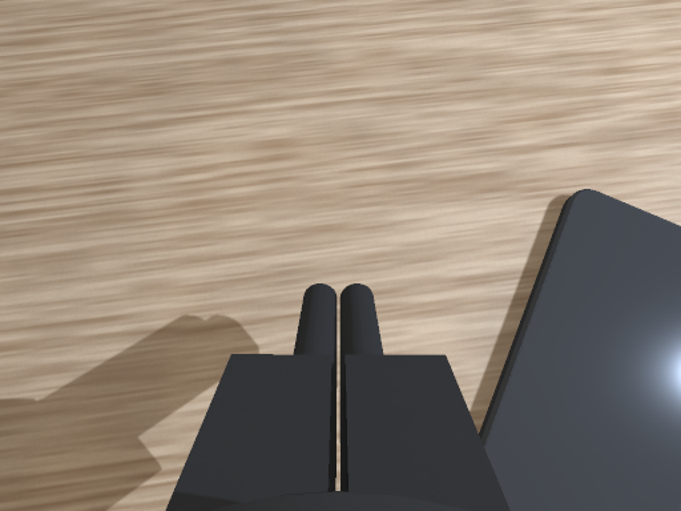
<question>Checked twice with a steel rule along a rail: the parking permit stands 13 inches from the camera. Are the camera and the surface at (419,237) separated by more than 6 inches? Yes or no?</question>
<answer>yes</answer>
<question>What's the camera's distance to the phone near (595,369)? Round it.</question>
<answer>7 inches</answer>
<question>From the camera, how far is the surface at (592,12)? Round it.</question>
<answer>9 inches</answer>
